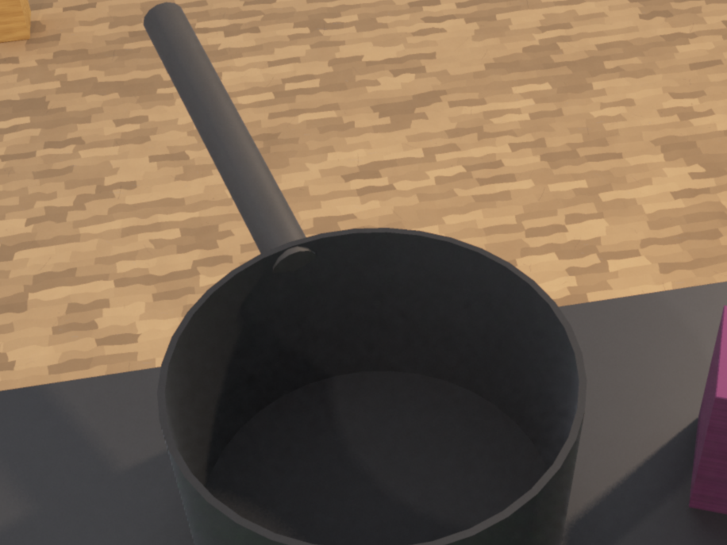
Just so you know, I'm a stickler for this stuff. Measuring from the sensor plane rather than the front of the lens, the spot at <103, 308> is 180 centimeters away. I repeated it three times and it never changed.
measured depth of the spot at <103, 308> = 180 centimeters
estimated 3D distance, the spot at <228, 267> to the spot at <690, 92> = 83.5 centimeters
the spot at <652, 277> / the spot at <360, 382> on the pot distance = 125.5 centimeters
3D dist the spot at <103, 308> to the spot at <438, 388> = 125.2 centimeters
